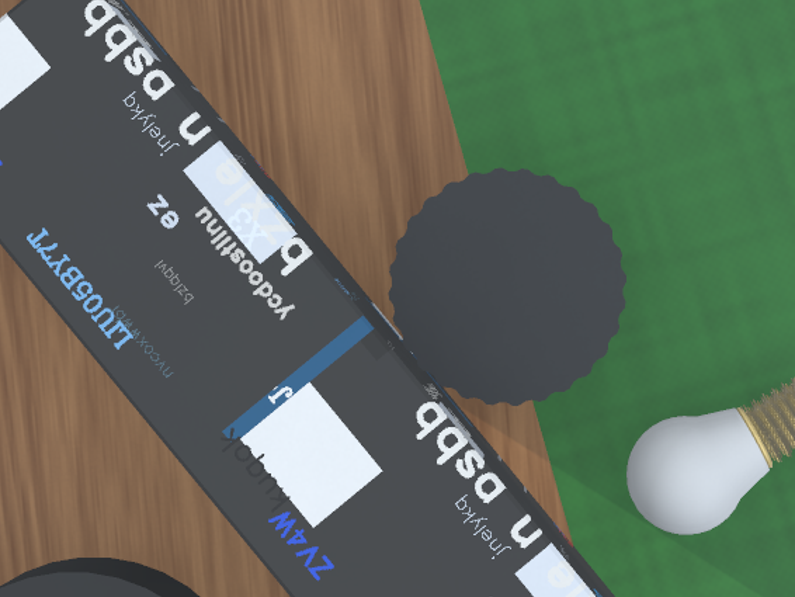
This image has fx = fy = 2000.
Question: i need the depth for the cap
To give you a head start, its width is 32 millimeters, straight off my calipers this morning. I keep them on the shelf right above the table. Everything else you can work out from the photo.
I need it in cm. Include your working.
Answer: Physical span = 3.2 cm (as stated)
Endpoints: (391, 287), (622, 287)
Span in the image = 622 - 391 = 231 px
Depth = focal length × physical span / span in the image = 2000 × 3.2 / 231 = 27.7 cm
